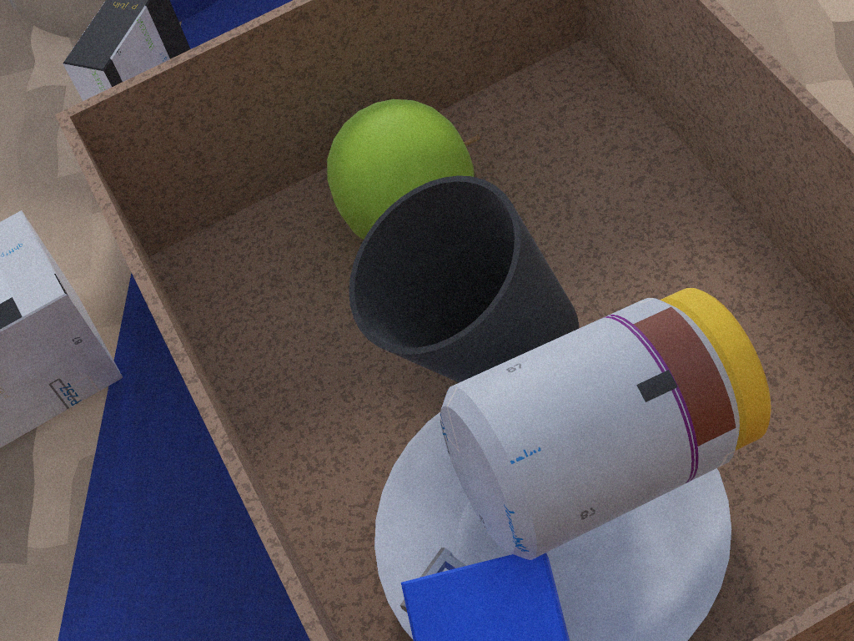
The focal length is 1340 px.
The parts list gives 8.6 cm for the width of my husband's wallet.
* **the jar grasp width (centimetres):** 7.3
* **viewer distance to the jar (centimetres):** 50.7
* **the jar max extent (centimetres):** 12.9
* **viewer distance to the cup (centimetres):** 64.5
